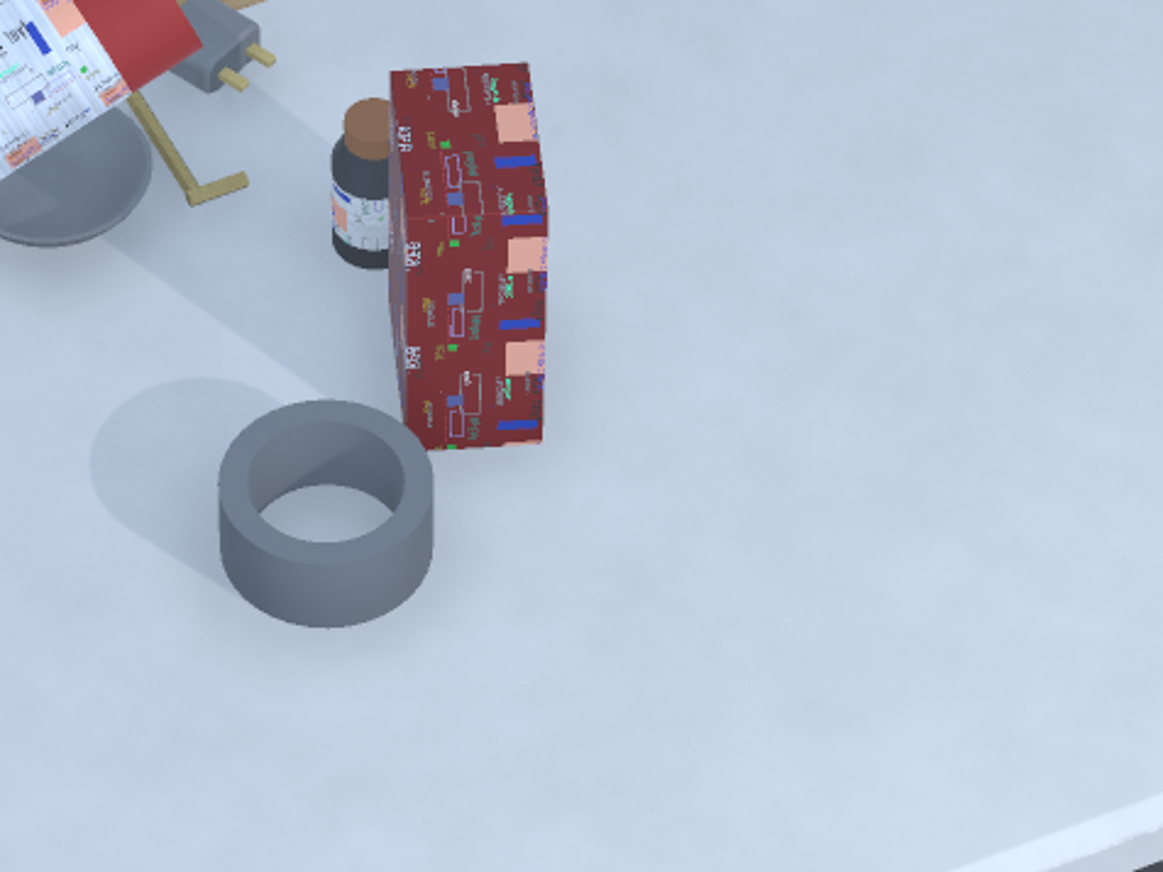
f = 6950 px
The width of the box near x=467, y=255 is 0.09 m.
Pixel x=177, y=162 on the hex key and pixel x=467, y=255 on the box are 0.32 m apart.
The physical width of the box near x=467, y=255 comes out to 0.09 m.
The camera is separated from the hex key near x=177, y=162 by 4.22 m.
